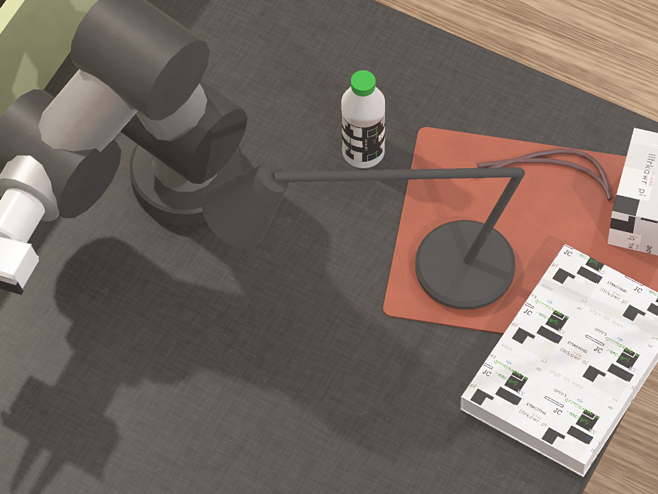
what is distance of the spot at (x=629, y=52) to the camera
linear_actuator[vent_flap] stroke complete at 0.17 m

4.51 m

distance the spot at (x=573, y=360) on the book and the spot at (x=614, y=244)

0.19 m

